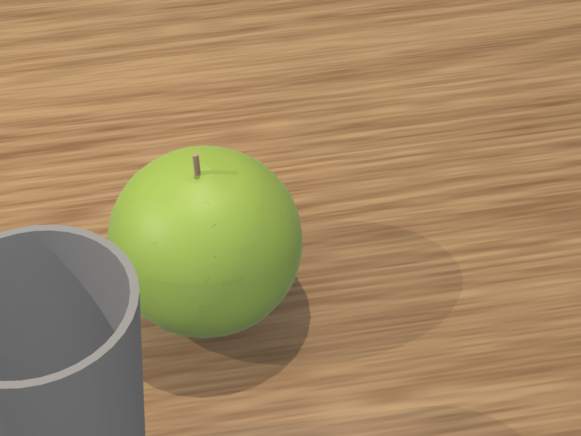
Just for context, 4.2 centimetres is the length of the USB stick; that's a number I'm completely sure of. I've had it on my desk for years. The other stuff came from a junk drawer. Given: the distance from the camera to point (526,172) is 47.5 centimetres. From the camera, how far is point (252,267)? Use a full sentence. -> Along the camera's viewing axis, point (252,267) is 37.9 centimetres out.
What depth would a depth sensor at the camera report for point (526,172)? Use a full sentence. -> Measured from the camera, point (526,172) is 47.5 centimetres away.
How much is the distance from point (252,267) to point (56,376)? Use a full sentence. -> The distance from point (252,267) to point (56,376) is 10.7 centimetres.
